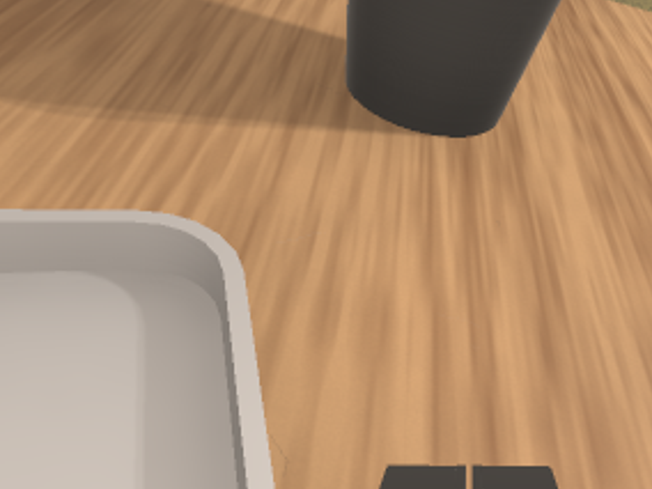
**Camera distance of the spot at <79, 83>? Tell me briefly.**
The spot at <79, 83> is at a depth of 0.217 m.

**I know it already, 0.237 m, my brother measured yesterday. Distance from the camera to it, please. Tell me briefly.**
Measured from the camera, the spot at <79, 83> is 0.237 m away.

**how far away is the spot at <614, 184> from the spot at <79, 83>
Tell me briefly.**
Measured in 3D, the distance from the spot at <79, 83> to the spot at <614, 184> is 0.195 m.

